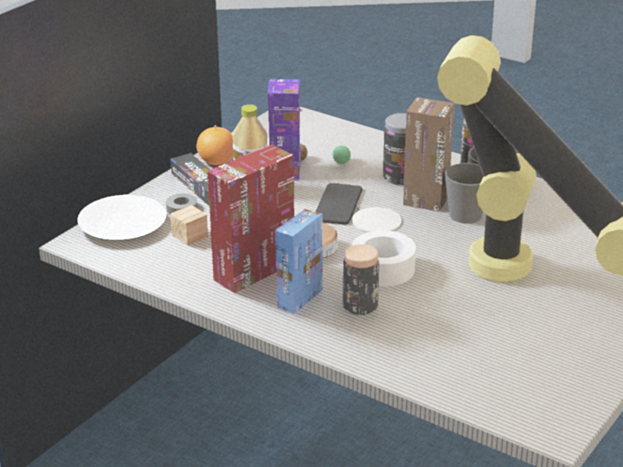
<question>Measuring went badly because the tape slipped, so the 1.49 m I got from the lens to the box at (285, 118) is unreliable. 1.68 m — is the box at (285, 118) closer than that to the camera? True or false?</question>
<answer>false</answer>
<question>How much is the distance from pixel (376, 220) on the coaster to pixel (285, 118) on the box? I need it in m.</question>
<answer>~0.28 m</answer>
